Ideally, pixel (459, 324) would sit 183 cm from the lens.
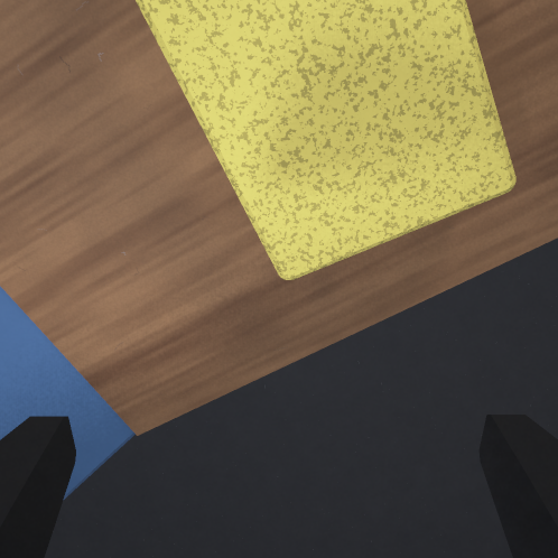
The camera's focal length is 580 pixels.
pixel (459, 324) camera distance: 128 cm.
